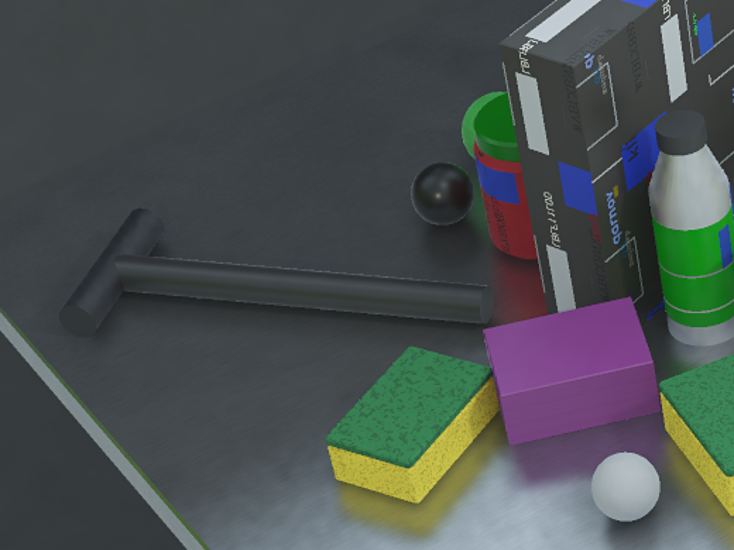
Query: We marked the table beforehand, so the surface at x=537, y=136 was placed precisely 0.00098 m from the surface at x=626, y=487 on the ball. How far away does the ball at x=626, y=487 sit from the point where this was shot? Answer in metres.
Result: 1.5 m
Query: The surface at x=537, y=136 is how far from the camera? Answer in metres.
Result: 1.6 m
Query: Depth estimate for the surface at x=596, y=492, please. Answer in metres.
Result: 1.5 m
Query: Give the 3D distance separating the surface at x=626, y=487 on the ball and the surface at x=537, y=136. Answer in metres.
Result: Roughly 0.2 m. The 0.00098 m figure must have the wrong number or unit.
